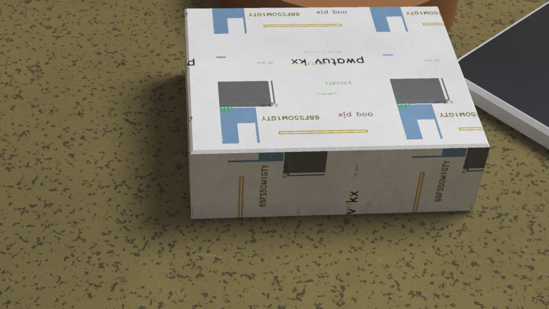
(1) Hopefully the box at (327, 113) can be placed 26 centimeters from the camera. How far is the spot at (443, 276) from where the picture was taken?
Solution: Estimated at 29.4 centimeters.
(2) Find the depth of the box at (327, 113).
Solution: Roughly 30.2 centimeters.
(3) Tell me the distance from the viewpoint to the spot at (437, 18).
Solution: The depth is 34.3 centimeters.
